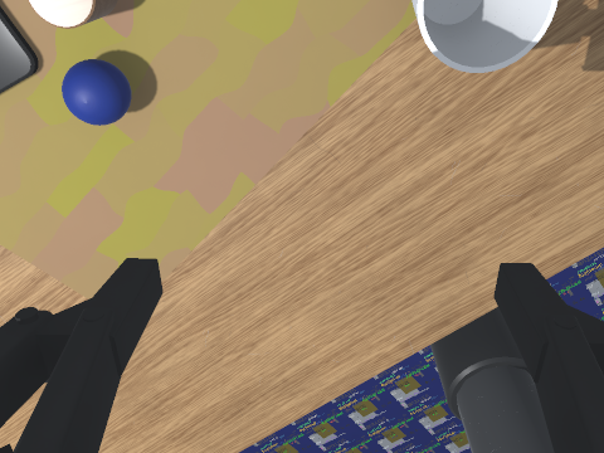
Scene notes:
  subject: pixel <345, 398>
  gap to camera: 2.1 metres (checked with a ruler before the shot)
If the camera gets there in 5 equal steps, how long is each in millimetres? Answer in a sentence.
Going by the figure you gave, it's 420 mm.
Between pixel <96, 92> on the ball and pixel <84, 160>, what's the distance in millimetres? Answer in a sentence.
I get 107 mm.
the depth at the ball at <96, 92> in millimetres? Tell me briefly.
427 mm.
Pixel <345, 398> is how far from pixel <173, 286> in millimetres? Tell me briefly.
Straight line: 1670 mm.
